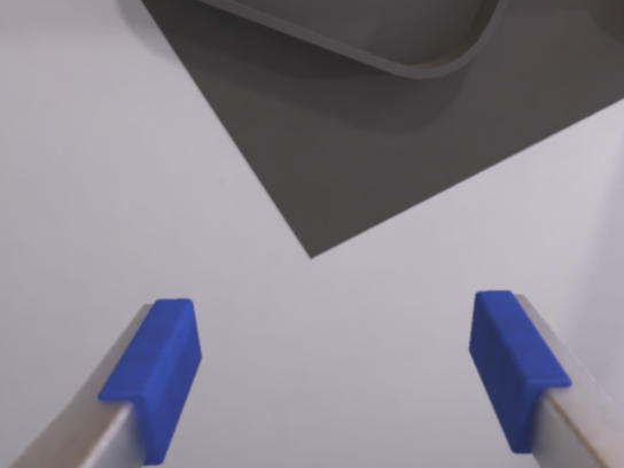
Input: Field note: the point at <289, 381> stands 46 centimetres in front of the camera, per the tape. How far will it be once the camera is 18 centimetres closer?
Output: 28 centimetres
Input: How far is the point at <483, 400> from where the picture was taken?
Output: about 47 centimetres
